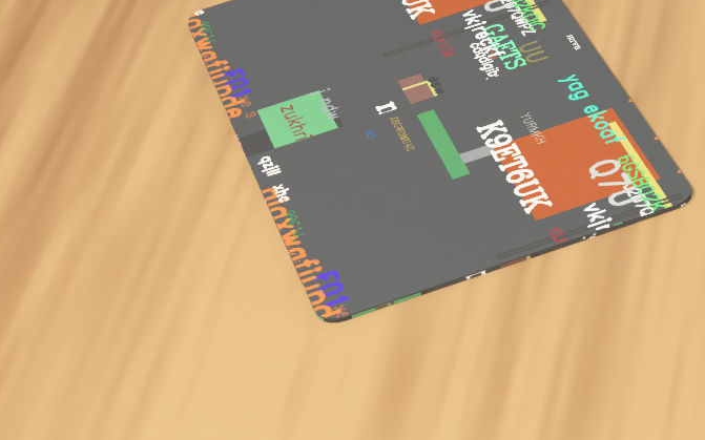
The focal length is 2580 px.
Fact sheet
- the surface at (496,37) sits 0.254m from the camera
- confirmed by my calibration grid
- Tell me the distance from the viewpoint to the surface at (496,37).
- 0.254m.
